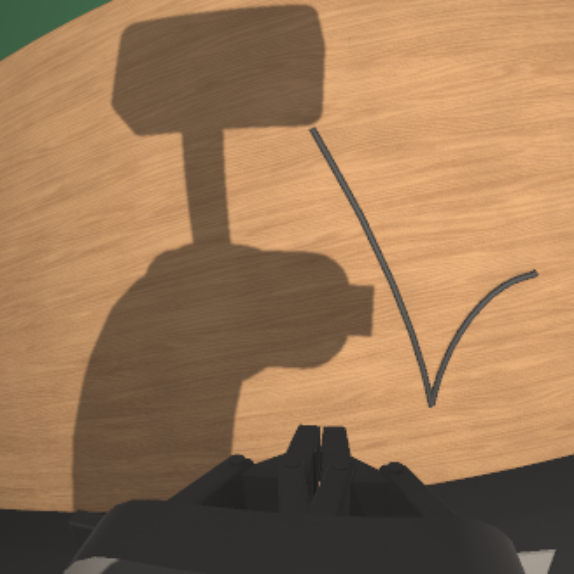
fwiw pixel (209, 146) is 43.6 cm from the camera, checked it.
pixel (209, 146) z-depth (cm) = 43.6
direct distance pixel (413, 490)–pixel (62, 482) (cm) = 62
